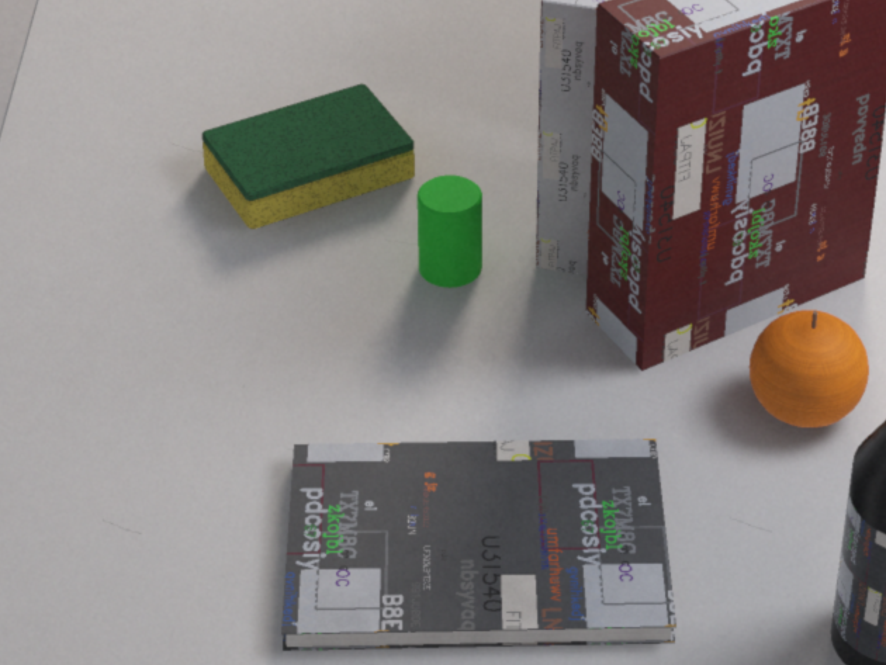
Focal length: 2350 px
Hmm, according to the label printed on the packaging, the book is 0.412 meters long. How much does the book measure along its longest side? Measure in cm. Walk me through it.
Physical size = 41.2 cm (as stated)
No estimate is needed, so the answer is 41.2 cm.
